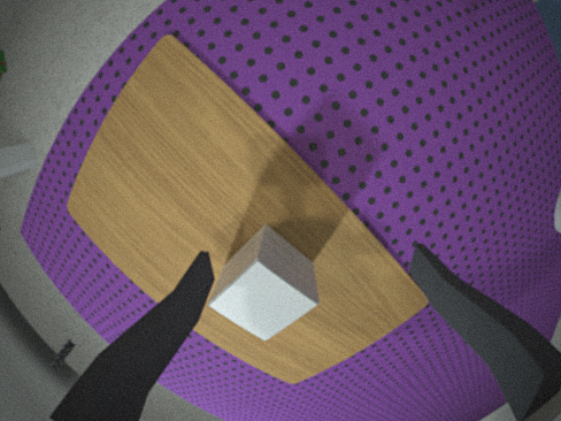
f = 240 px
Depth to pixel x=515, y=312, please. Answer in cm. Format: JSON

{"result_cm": 22.5}

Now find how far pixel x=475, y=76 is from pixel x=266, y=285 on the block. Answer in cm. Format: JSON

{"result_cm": 22.8}

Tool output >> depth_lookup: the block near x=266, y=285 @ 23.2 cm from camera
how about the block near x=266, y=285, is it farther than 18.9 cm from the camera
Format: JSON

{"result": true}

